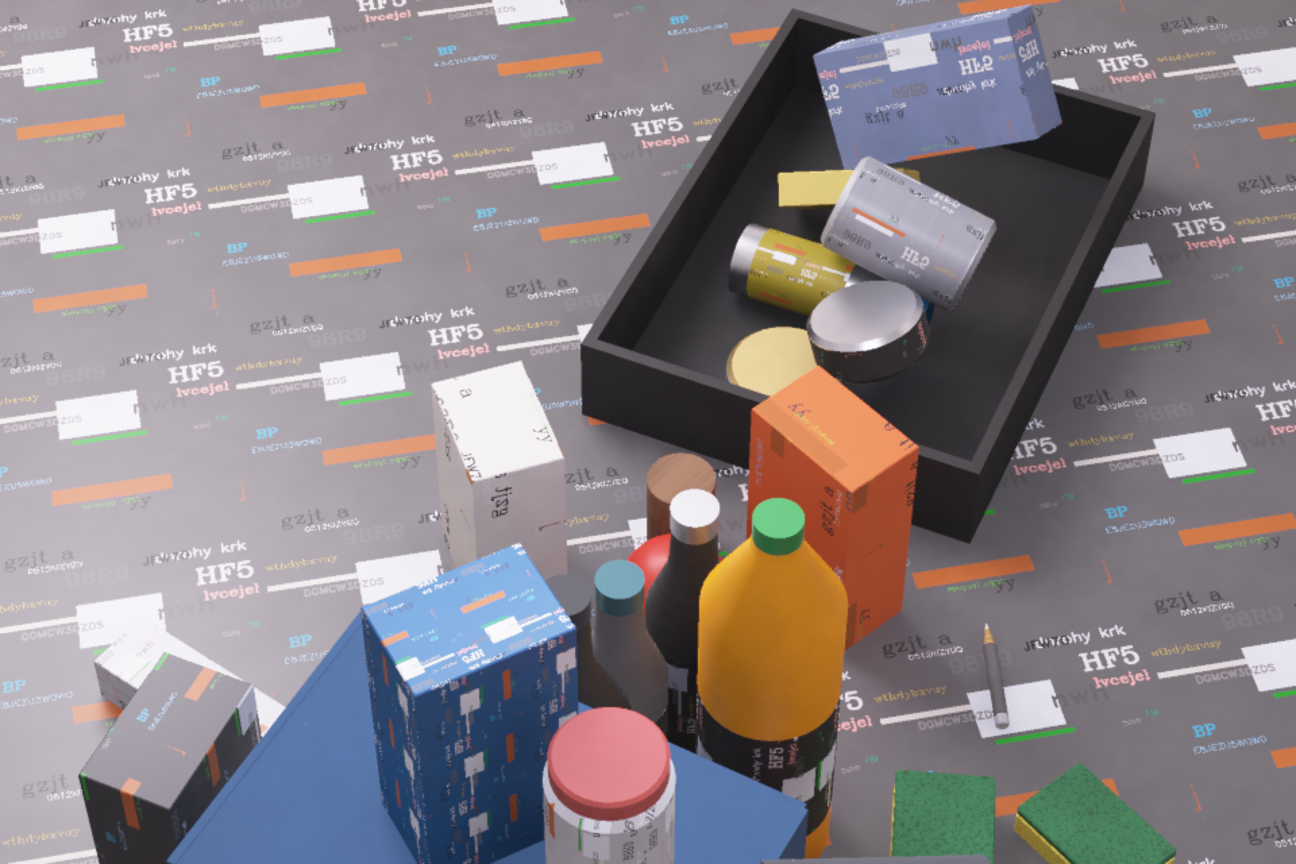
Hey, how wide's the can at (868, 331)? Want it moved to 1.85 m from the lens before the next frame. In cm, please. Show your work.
Distance from the camera ≈ 212.7 cm
Edges: (812, 346), (925, 317)
Size in pixels = √((925 − 812)² + (346 − 317)²) = 117 px
Focal length ≈ 3000 px
Actual size = distance from the camera × size in pixels / focal length = 212.7 × 117 / 3000 = 8.3 cm
